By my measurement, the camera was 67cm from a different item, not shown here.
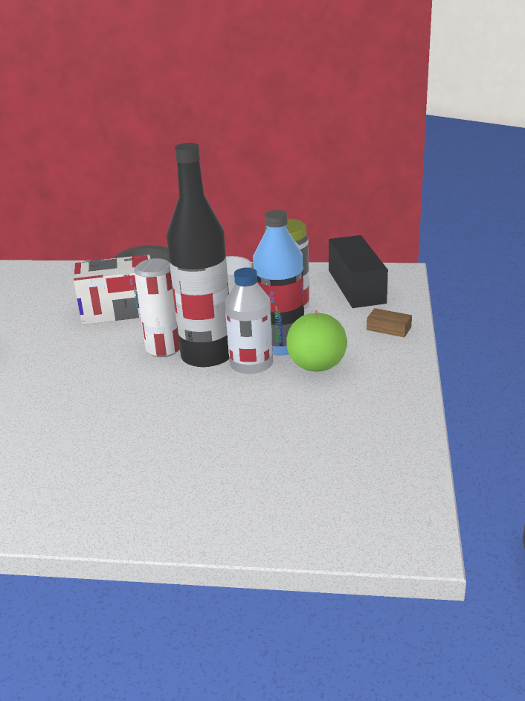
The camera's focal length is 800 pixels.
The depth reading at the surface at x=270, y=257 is 106.3cm.
